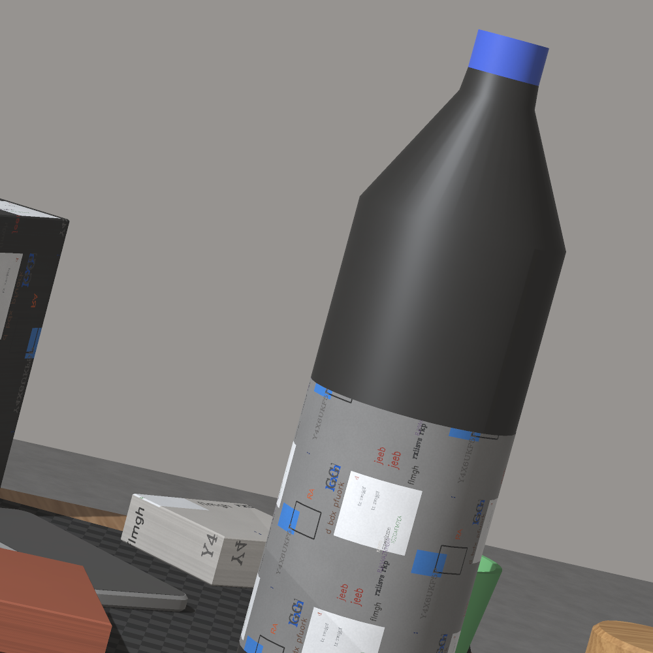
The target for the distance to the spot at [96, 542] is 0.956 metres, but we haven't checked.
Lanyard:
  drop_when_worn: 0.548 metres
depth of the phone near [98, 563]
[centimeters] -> Looks like 145.1 cm.
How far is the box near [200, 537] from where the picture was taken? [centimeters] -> I'd say 152.2 cm.
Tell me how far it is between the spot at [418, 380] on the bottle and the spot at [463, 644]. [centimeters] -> They're about 19.8 cm apart.
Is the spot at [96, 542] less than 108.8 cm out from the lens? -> No.
